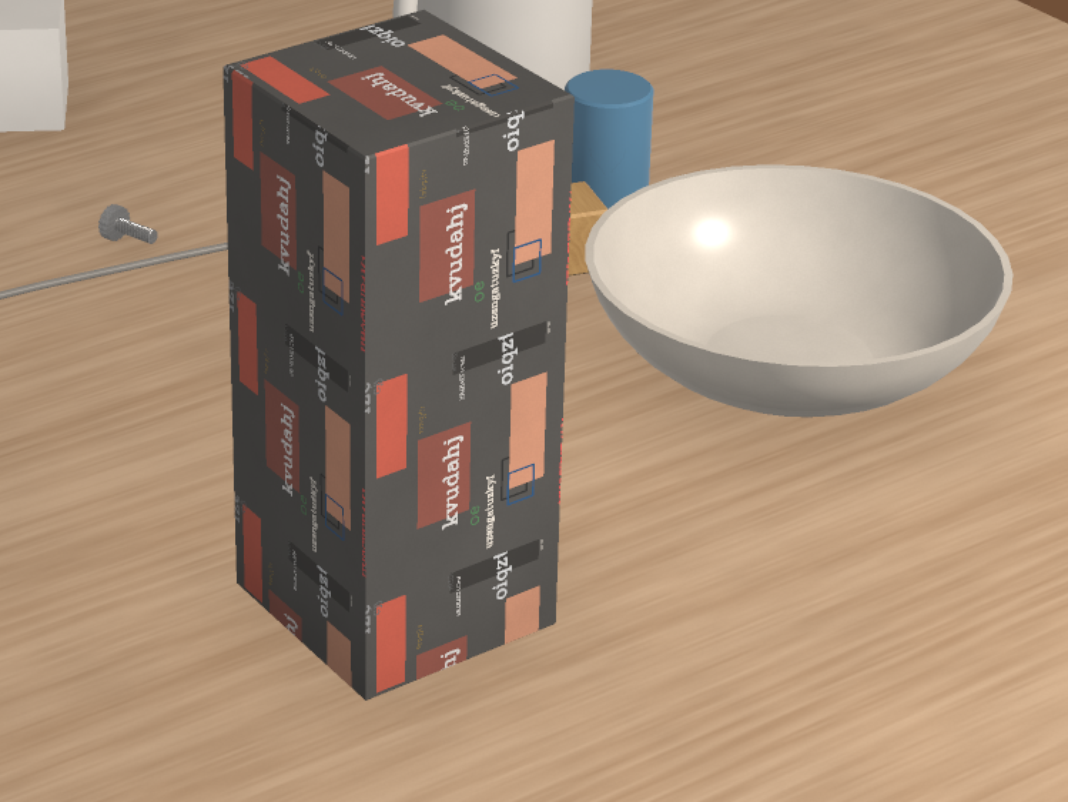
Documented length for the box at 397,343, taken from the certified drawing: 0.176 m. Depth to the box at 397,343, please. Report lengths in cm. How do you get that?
Actual size ≈ 17.6 cm (from the question)
Edges: (396, 18), (414, 680)
Size in pixels = √((414 - 396)² + (680 - 18)²) = 662 px
Focal length ≈ 2920 px
Distance = focal length · actual size / size in pixels = 2920 · 17.6 / 662 = 77.6 cm
